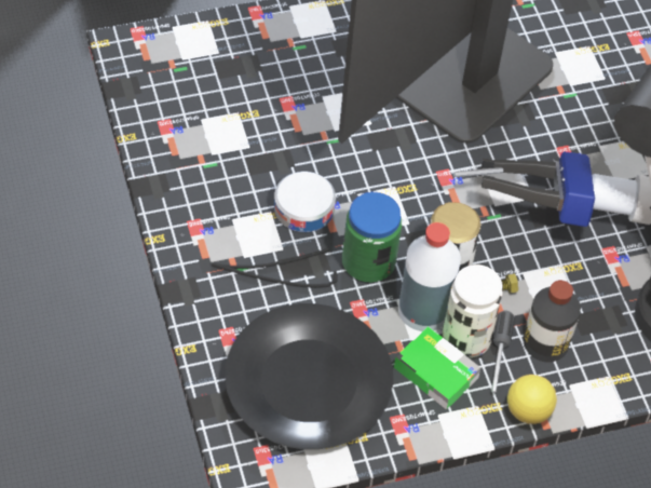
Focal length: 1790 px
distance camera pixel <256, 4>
2.74m

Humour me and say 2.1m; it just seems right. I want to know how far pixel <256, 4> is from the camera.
2.74m

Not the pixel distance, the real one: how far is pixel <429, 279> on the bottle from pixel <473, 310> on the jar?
0.07m

